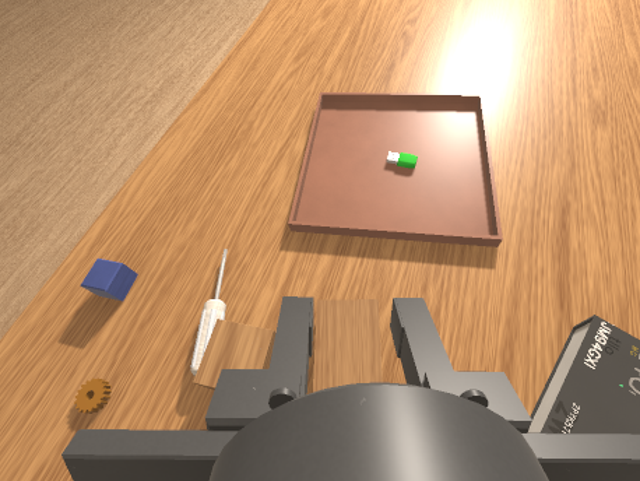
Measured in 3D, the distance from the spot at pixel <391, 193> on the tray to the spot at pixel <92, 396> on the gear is 0.32 m.
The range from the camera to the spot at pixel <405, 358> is 0.102 m.
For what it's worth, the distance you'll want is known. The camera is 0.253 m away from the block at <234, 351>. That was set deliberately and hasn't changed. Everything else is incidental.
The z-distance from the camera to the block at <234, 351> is 0.253 m.
